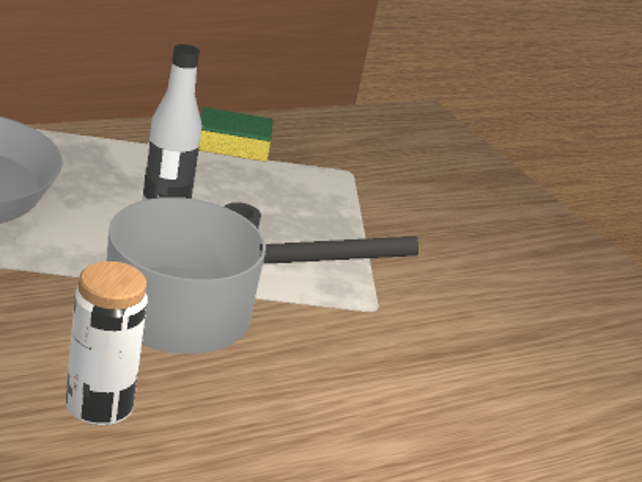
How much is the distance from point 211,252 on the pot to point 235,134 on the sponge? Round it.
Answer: Approx. 0.3m
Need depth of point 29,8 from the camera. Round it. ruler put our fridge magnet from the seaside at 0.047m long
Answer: Approx. 1.8m
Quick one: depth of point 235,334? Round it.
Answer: Approx. 1.3m
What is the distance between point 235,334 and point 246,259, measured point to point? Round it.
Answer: Approx. 0.1m
